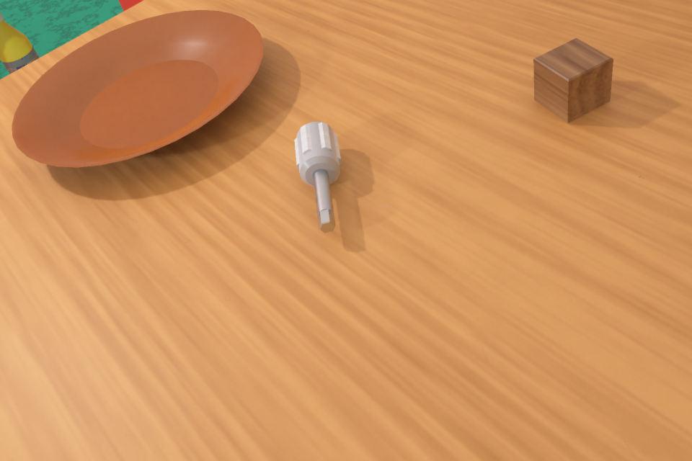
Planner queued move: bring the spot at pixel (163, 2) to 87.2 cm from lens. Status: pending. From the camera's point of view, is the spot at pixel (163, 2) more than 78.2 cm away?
No

